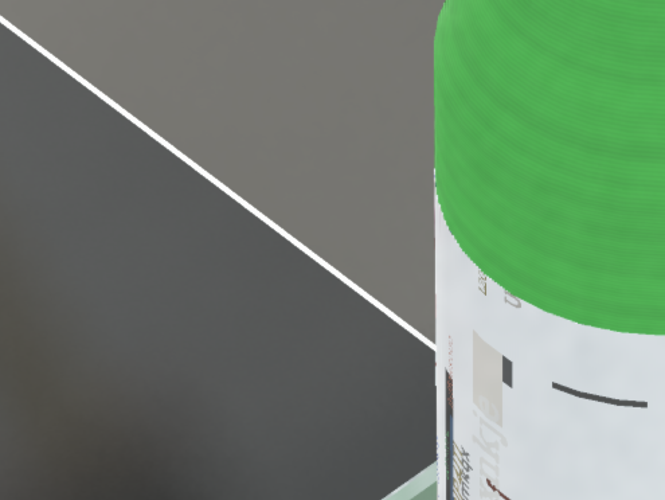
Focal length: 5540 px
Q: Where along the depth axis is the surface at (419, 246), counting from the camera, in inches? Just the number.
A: 35.1
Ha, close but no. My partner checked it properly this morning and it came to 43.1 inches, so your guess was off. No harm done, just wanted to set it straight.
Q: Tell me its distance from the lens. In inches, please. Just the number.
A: 43.1
